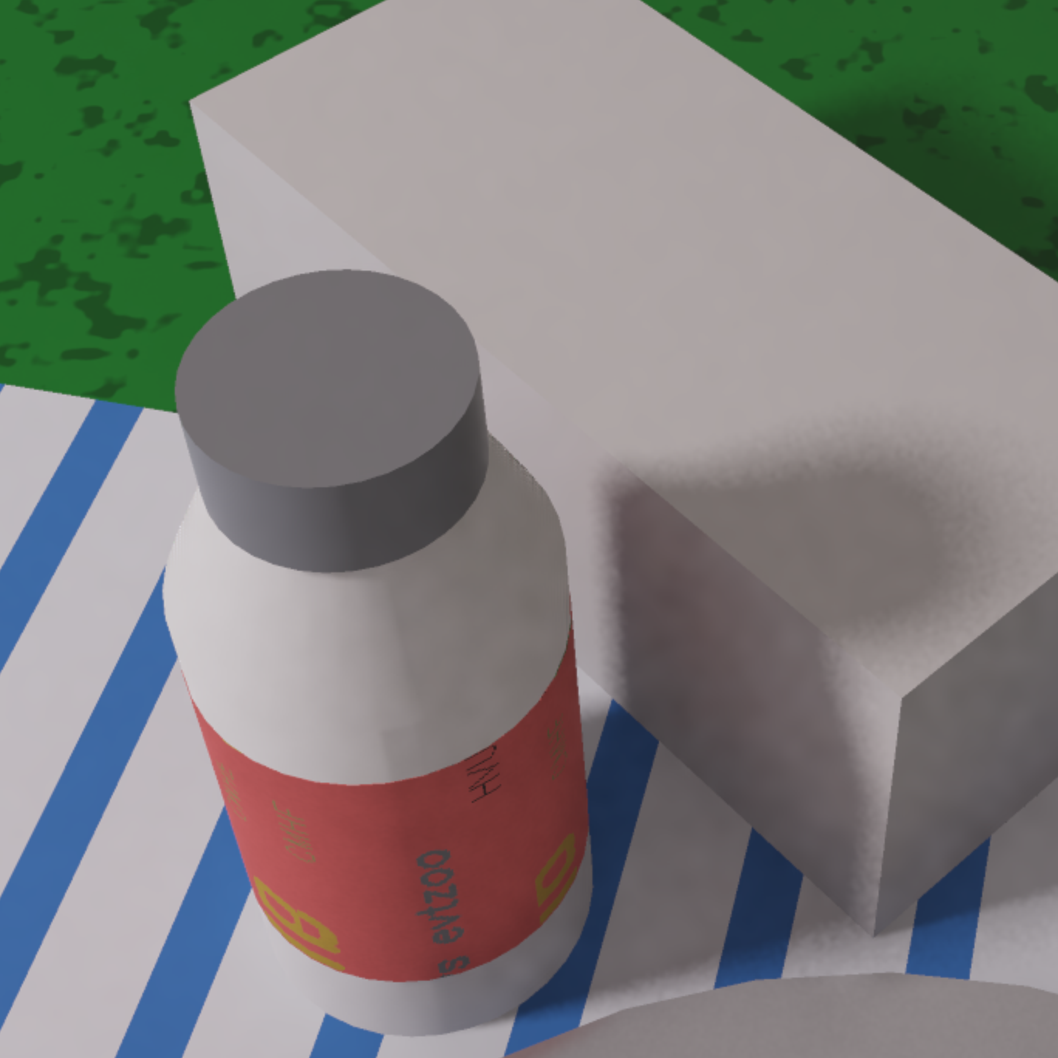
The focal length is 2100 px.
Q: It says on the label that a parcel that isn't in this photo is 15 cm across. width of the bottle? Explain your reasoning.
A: Distance from the camera ≈ 22.8 cm
Edges: (193, 709), (569, 594)
Size in pixels = √((569 − 193)² + (709 − 594)²) = 393 px
Physical size = distance from the camera × size in pixels ÷ focal length = 22.8 × 393 ÷ 2100 = 4.3 cm
